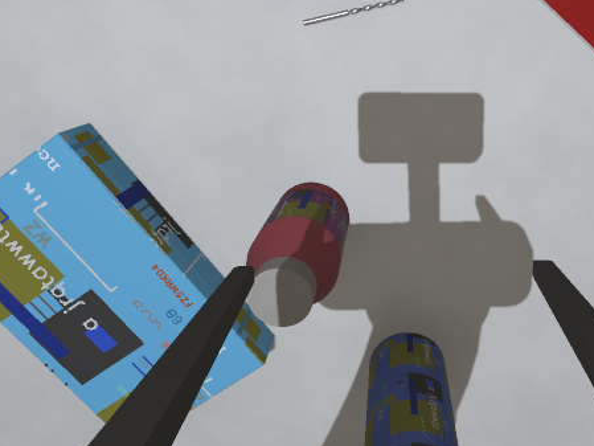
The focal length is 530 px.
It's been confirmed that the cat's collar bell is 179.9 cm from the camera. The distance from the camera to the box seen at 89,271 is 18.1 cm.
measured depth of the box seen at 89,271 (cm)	18.1
